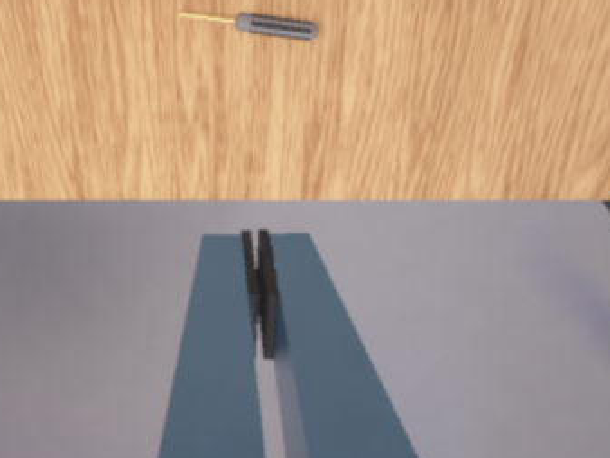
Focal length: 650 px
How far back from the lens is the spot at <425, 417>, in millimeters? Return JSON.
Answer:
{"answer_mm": 1867}
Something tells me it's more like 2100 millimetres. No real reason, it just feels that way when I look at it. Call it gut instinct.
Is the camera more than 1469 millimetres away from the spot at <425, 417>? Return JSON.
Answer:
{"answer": true}
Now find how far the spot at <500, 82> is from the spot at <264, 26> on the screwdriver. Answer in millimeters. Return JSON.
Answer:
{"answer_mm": 173}
